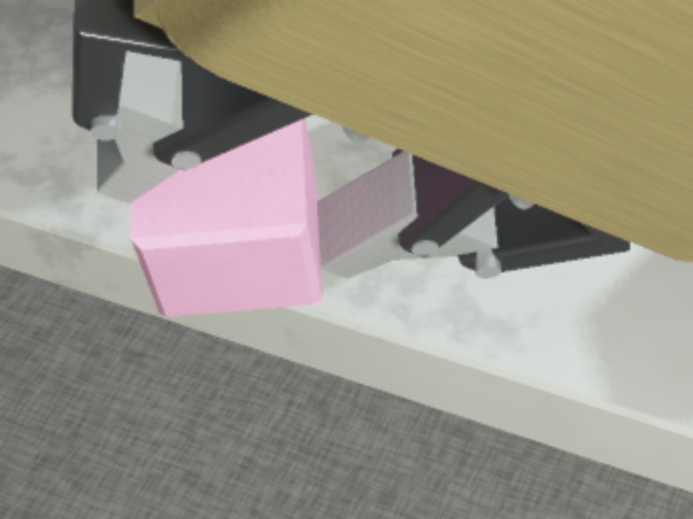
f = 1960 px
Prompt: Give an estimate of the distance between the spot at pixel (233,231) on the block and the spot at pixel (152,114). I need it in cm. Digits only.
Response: 2.9

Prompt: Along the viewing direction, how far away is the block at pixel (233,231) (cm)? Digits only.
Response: 31.3

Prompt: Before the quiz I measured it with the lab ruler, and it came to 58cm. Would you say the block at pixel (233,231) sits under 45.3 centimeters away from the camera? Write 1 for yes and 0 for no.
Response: 0

